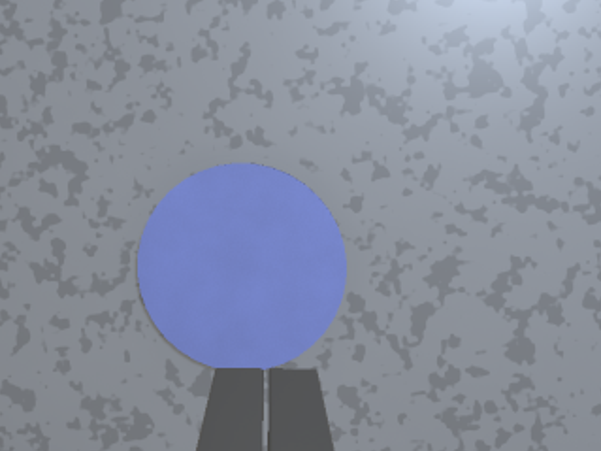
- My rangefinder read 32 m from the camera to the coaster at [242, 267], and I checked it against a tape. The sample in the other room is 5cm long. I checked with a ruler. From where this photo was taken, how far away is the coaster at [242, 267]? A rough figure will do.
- Roughly 32cm. The 32 m figure must have the wrong number or unit.
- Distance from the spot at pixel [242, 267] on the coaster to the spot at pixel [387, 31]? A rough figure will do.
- 12cm.
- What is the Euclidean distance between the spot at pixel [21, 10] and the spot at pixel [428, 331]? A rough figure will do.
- 23cm.
